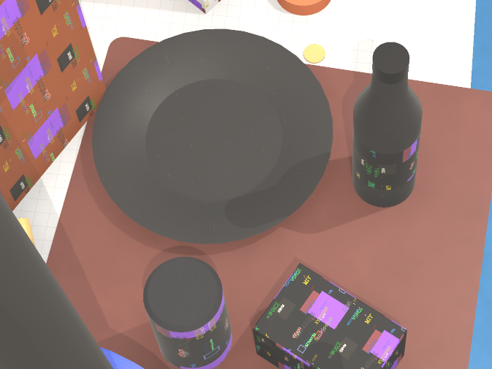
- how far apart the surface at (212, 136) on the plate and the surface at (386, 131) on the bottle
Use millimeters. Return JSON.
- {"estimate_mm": 230}
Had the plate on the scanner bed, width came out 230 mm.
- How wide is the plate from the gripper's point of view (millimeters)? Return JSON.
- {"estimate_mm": 230}
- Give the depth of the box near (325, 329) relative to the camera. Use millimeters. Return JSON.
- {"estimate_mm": 1198}
